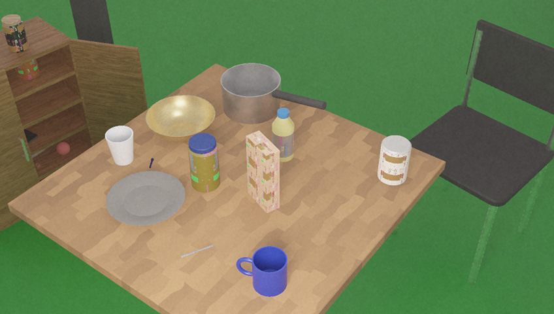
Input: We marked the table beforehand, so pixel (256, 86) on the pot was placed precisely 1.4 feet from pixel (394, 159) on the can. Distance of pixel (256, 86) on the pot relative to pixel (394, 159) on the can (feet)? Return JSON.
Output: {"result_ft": 1.4}
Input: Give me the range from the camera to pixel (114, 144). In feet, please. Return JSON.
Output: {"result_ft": 4.4}
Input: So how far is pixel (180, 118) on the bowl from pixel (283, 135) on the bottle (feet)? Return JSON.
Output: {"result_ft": 0.9}
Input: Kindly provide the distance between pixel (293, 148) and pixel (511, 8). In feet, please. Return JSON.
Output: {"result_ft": 8}
